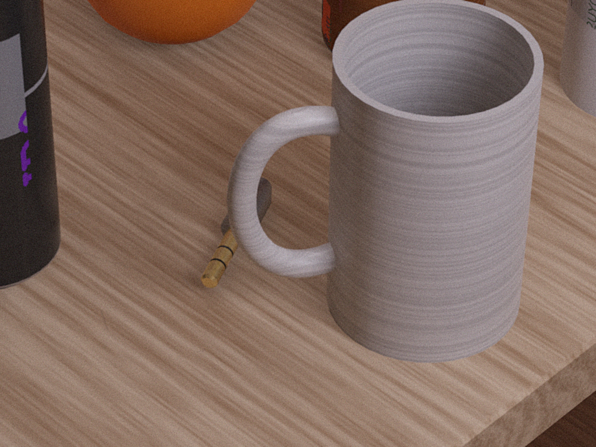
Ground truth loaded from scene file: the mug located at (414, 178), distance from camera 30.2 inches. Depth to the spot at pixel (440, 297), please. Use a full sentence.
Along the camera's viewing axis, the spot at pixel (440, 297) is 31.5 inches out.
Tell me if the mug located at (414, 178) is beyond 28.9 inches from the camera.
Yes.
